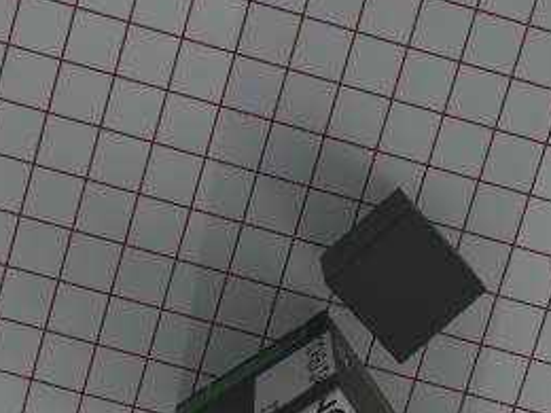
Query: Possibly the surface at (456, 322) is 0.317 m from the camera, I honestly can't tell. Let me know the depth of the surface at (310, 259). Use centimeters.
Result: 35.8
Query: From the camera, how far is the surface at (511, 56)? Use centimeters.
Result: 34.6
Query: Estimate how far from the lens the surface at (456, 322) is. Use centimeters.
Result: 36.2
